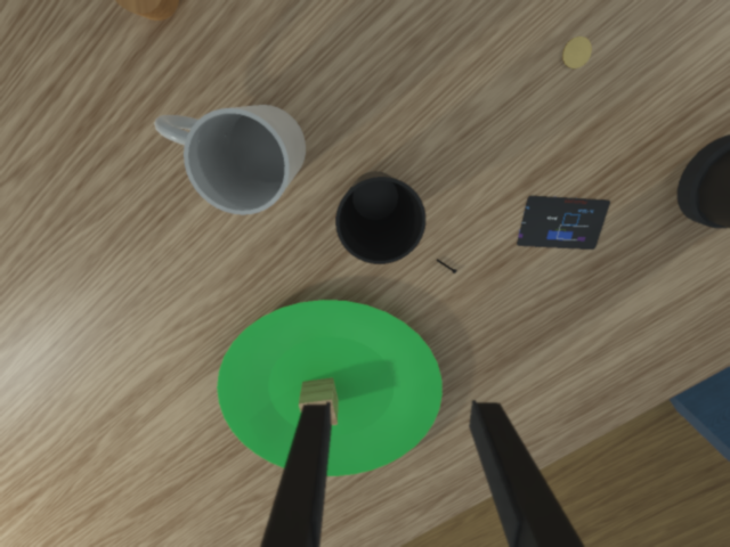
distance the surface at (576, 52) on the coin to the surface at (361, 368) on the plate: 38.2 centimetres.
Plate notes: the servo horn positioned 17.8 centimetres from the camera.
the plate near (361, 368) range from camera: 47.1 centimetres.
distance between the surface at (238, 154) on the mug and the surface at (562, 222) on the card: 32.9 centimetres.
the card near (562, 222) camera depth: 40.5 centimetres.
